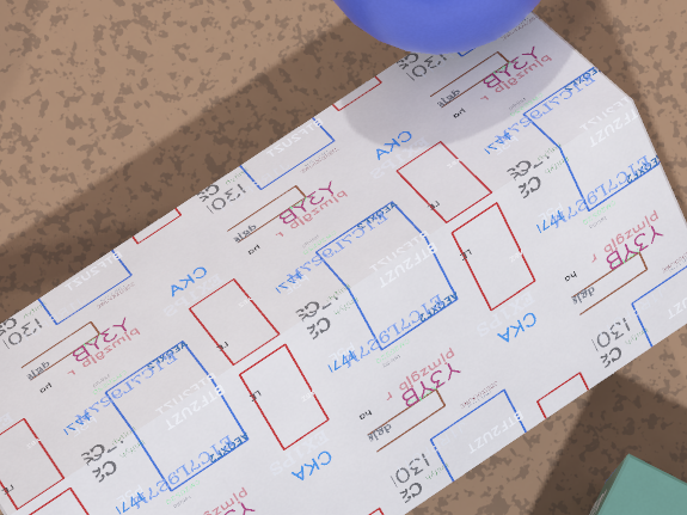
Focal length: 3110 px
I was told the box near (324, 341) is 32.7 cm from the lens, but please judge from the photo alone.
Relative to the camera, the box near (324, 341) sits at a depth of 79.2 cm.
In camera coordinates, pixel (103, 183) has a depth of 89.6 cm.
